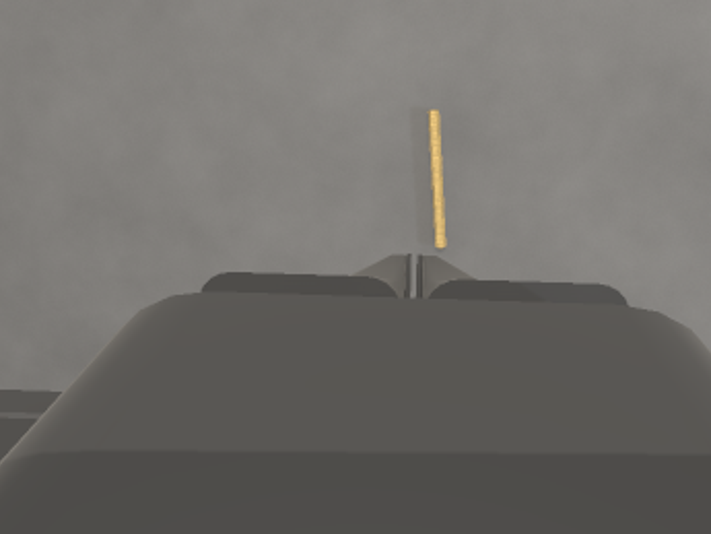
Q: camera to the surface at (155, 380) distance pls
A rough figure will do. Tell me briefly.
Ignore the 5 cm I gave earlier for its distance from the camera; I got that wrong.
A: Estimated at 6 cm.
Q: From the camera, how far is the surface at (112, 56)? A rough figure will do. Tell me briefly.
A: 34 cm from the camera.
